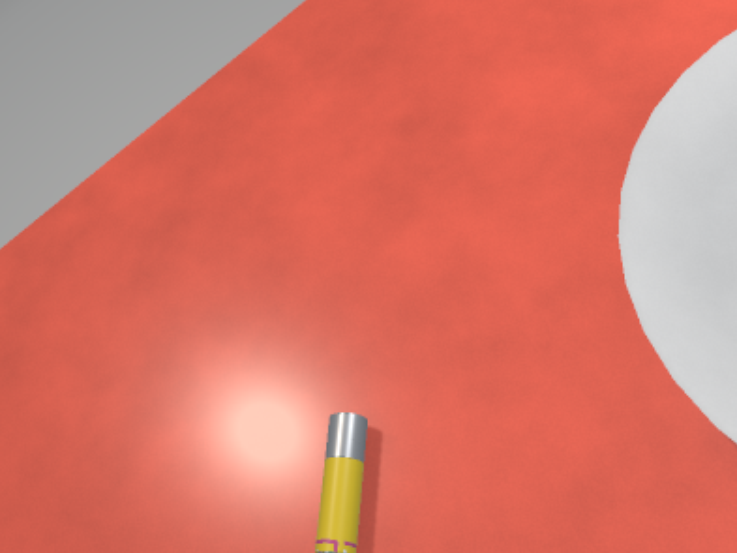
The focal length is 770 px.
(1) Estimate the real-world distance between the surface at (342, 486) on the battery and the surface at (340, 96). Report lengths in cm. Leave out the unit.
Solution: 19
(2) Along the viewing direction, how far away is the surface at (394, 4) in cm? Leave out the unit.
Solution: 39
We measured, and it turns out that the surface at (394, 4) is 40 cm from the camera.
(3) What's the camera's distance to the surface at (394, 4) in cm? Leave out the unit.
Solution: 40
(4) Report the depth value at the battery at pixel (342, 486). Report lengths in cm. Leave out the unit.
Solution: 27
